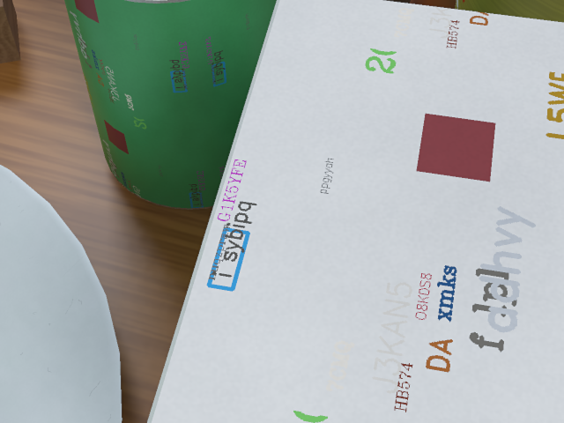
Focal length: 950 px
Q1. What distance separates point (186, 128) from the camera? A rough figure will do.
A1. It's 32 cm away.

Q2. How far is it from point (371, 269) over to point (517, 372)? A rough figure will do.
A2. About 3 cm, straight-line.

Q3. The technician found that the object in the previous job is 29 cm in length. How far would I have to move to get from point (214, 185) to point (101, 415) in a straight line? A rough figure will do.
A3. About 10 cm, straight-line.

